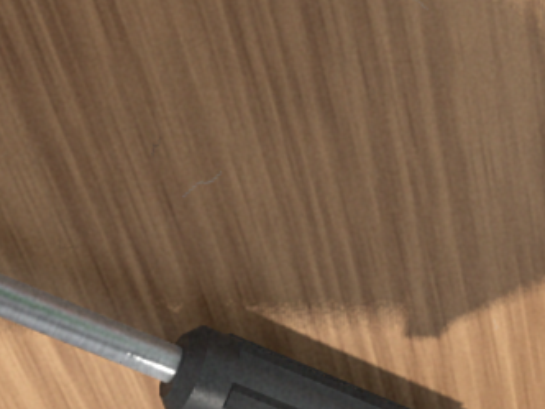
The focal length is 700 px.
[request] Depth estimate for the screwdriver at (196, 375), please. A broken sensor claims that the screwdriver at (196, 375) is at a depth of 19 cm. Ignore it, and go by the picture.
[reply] 13.8 cm
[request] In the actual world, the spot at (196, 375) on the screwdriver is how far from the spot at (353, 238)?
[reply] 4.4 cm
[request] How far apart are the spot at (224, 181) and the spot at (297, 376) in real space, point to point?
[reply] 4.3 cm
